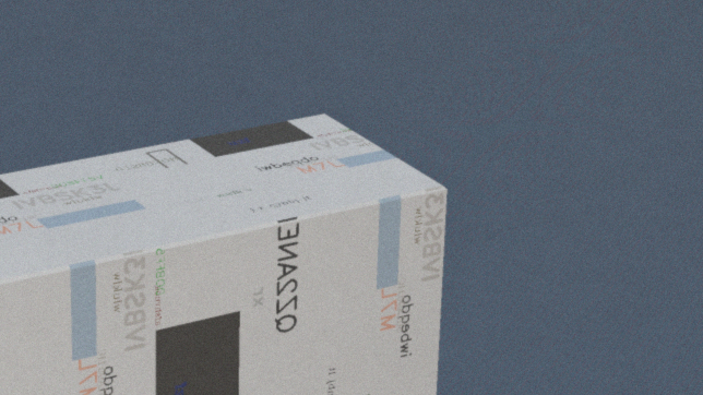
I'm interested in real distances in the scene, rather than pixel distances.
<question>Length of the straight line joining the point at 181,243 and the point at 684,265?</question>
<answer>2686 mm</answer>
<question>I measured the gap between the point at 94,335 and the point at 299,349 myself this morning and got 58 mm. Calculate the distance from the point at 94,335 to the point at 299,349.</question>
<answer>58 mm</answer>
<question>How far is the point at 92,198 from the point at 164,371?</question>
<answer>47 mm</answer>
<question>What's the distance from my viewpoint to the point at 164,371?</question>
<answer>559 mm</answer>
